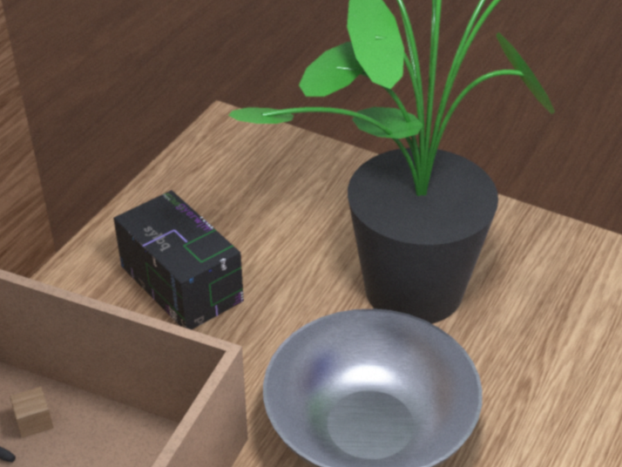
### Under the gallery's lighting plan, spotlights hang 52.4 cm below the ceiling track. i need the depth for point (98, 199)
266.2 cm

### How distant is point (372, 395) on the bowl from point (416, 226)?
15.7 cm

